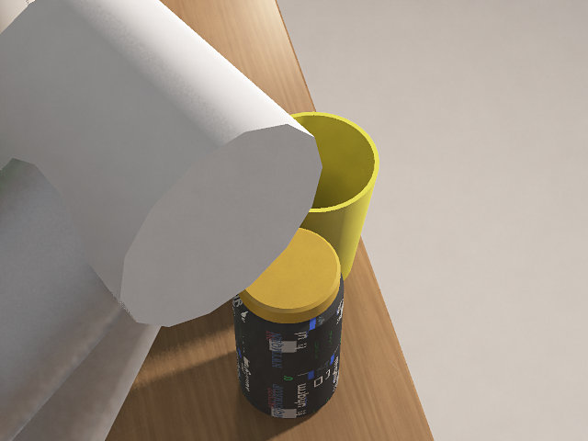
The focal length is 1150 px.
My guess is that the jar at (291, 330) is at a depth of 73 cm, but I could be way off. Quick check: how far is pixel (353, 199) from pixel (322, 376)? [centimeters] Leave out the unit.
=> 11.4
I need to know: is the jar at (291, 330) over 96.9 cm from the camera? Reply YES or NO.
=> NO
